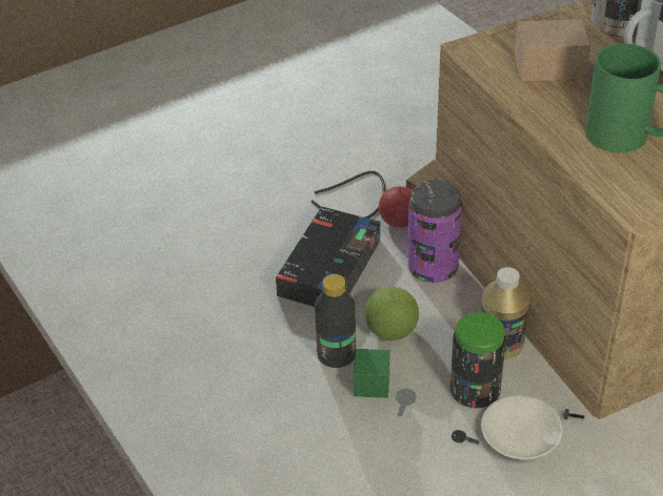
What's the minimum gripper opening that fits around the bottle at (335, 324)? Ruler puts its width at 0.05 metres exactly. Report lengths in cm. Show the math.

True span = 5.0 cm, as given
Answer: 5.0 cm
